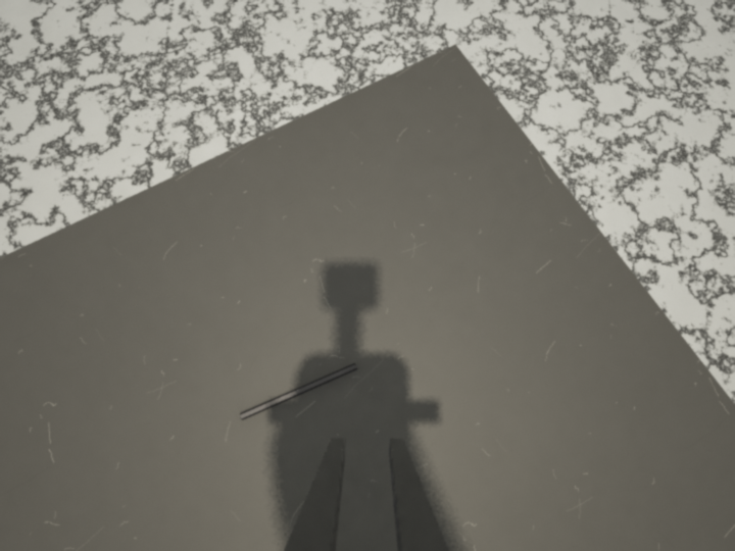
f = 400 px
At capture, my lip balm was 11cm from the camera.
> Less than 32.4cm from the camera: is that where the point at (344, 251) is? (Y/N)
Y
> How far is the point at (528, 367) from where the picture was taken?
22.2cm
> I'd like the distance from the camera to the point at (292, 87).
104.3cm
